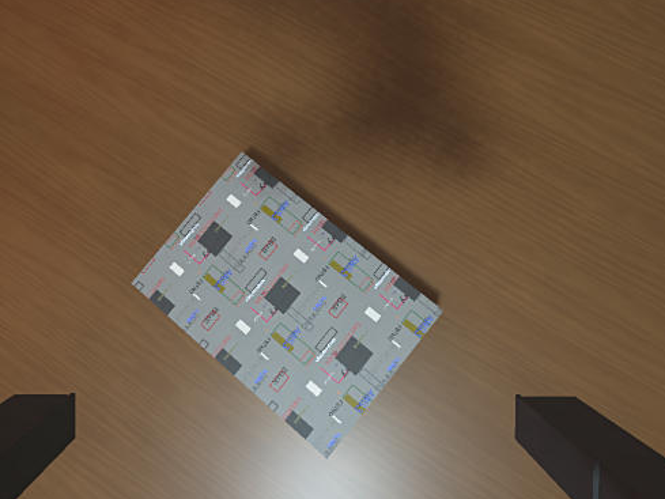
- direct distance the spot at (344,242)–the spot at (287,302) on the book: 6 cm
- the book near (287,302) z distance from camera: 39 cm
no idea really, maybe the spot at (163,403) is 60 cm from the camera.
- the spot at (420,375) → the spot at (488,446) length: 7 cm
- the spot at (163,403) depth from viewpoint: 41 cm
